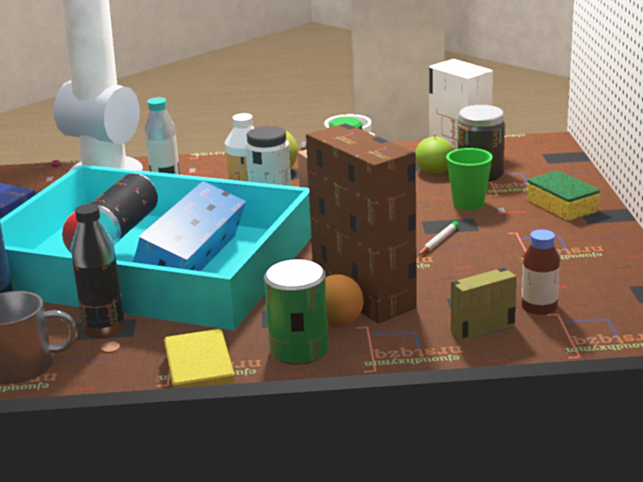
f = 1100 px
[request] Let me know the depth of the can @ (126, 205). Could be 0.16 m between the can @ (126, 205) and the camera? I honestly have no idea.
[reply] 1.55 m.
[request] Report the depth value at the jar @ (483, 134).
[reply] 1.79 m.
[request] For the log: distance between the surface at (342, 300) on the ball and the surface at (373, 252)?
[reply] 0.07 m.
